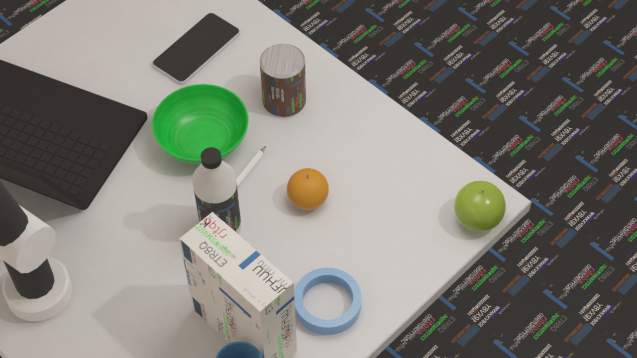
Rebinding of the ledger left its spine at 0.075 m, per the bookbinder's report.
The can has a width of 0.07 m.
